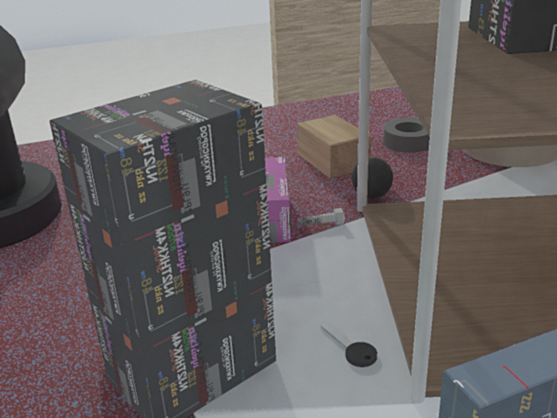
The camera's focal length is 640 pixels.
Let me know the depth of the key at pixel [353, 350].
Close to 42.3 centimetres.

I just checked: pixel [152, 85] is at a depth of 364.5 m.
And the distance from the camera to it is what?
That 364.5 m doesn't fit this picture. I'd estimate 364.5 centimetres.

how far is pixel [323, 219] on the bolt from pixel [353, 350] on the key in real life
I get 16.8 centimetres.

